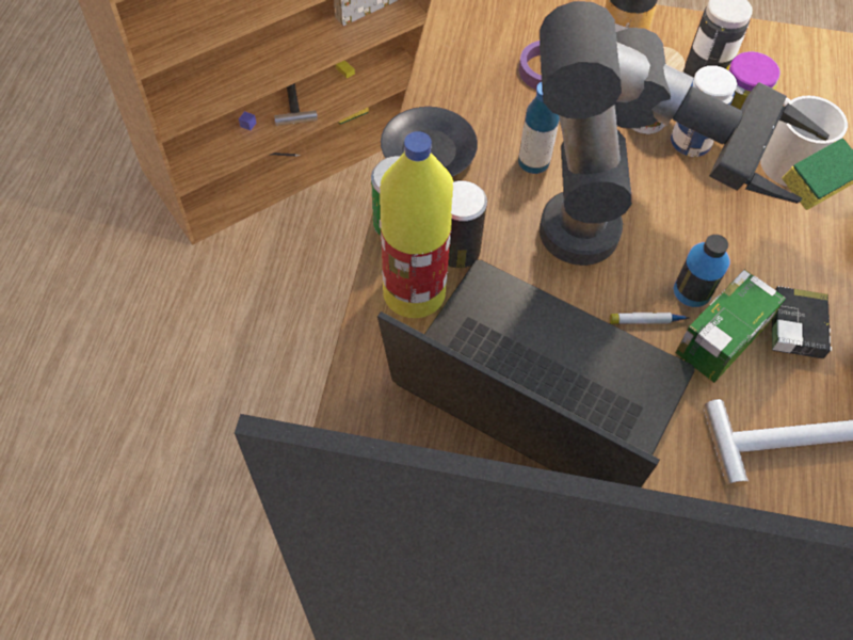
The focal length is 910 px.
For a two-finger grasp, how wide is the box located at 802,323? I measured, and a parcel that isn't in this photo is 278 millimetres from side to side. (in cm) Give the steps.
Distance ≈ 124.0 cm
Opposite edges: (772, 319), (828, 325)
Apparent size = √((828 - 772)² + (325 - 319)²) = 56 px
Real size = distance × apparent size / focal length = 124.0 × 56 / 910 = 7.6 cm
